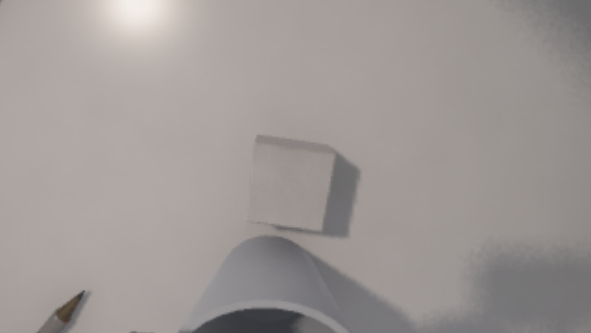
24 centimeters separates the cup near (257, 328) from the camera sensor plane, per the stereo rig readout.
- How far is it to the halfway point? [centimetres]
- 12 cm
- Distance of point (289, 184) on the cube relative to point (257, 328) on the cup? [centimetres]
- Approx. 9.5 cm
